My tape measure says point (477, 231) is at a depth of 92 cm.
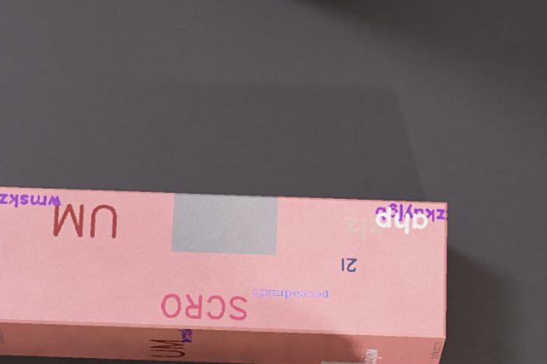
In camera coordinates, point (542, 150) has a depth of 93 cm.
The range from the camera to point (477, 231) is 92 cm.
